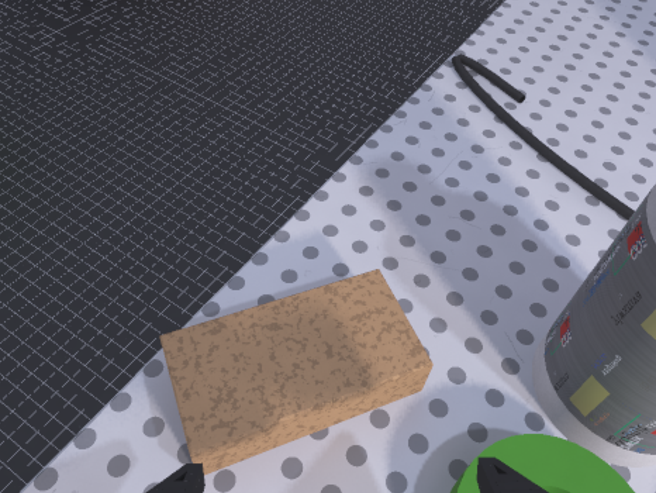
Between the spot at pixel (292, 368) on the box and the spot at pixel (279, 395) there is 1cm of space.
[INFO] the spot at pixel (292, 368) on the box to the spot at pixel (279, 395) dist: 1cm
